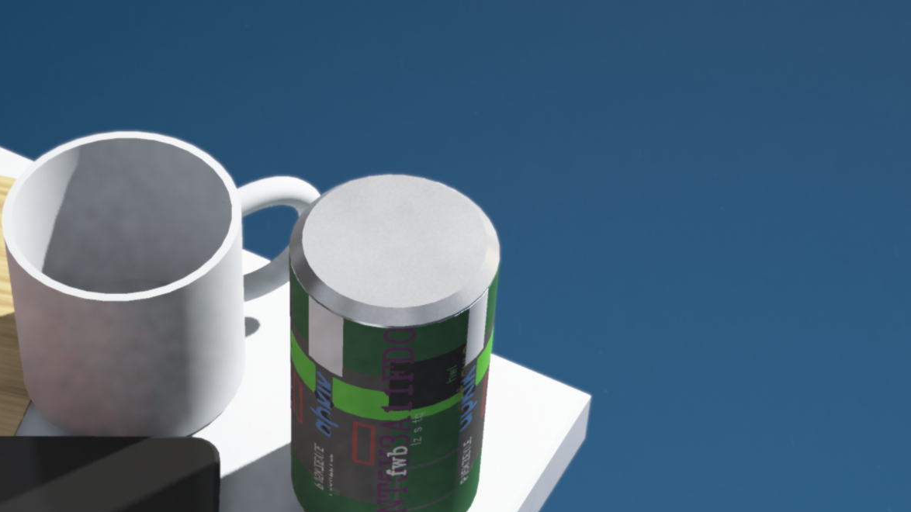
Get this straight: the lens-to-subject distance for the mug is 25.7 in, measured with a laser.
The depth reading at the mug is 25.7 in.
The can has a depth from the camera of 21.4 in.
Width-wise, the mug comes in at 2.8 in.
